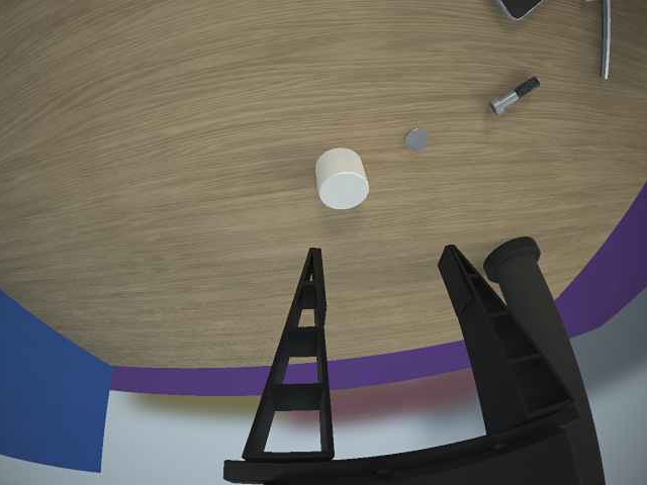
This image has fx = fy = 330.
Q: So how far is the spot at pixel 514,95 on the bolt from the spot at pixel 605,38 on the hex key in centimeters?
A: 11.9 centimetres.
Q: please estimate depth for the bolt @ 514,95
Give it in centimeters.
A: 21.7 centimetres.
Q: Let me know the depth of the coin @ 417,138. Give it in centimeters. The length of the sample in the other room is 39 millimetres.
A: 26 centimetres.
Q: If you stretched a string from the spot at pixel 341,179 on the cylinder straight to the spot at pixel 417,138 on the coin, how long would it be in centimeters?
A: 7.8 centimetres.
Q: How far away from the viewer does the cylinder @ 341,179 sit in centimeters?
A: 24.8 centimetres.
